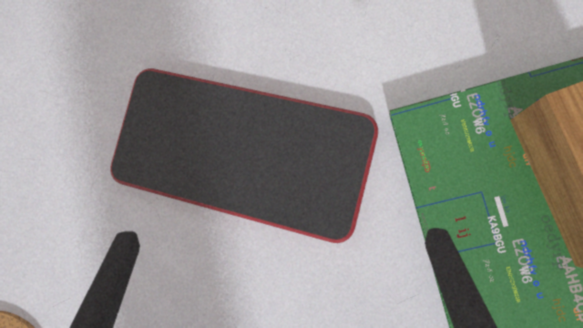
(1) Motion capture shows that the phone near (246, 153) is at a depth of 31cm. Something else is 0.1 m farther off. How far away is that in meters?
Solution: 0.41 m
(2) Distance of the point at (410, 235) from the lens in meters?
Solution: About 0.294 m
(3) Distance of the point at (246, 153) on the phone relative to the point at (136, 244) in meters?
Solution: About 0.137 m
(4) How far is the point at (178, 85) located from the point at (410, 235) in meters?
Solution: About 0.194 m
